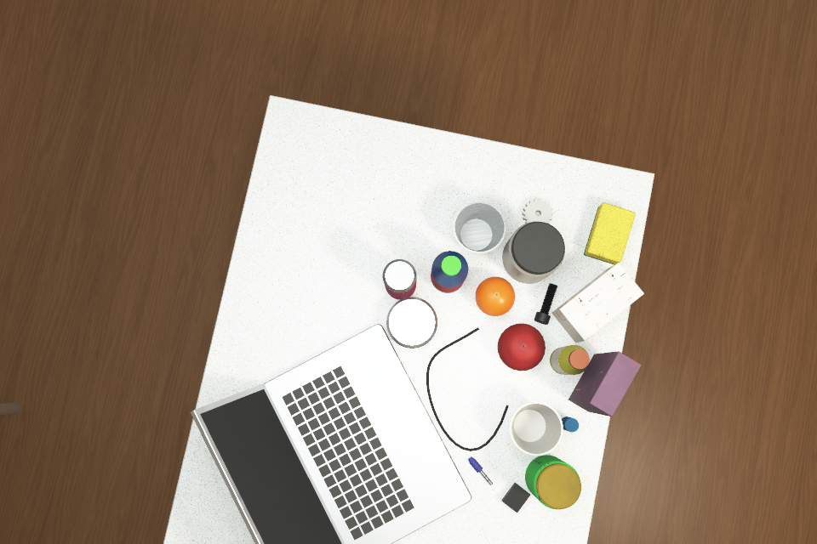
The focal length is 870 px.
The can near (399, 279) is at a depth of 1.36 meters.
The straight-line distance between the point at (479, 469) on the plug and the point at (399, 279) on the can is 0.35 meters.
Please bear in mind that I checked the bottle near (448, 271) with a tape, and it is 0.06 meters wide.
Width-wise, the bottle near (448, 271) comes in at 0.06 meters.
